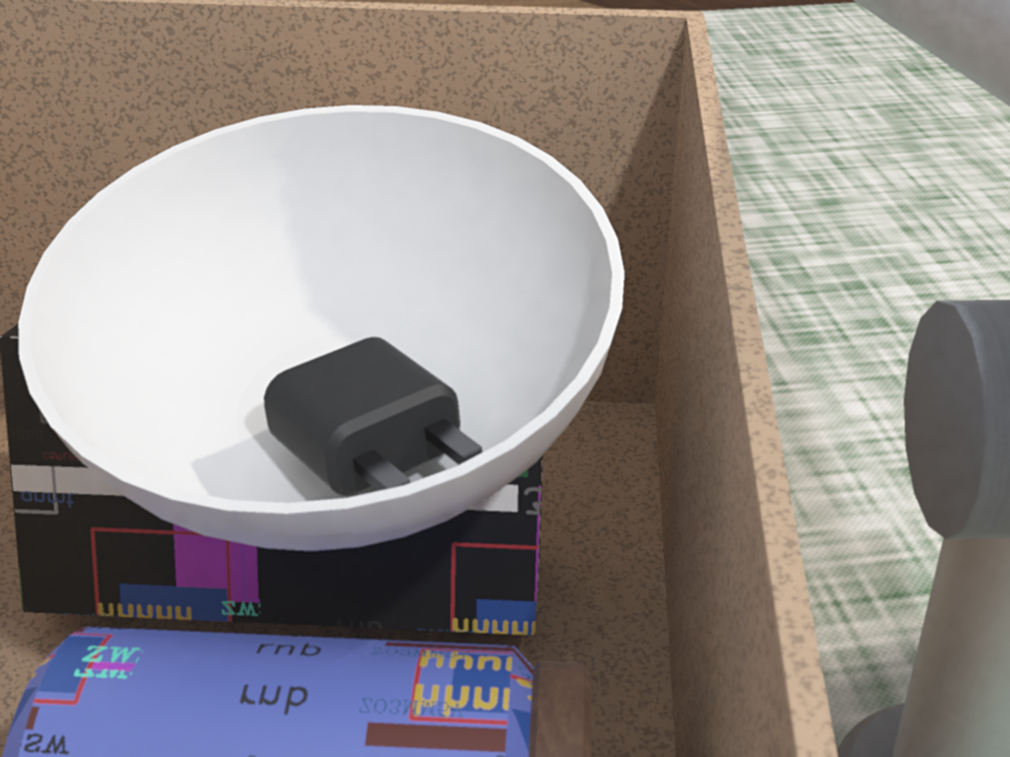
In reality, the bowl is 15.4 centimeters wide.
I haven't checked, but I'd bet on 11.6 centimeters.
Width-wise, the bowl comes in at 15.4 centimeters.
